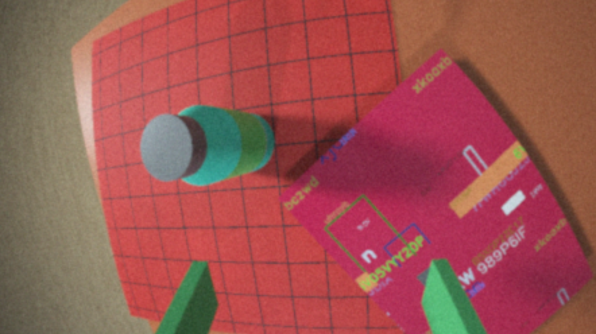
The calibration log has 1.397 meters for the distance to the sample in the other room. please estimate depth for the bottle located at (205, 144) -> 0.136 meters.
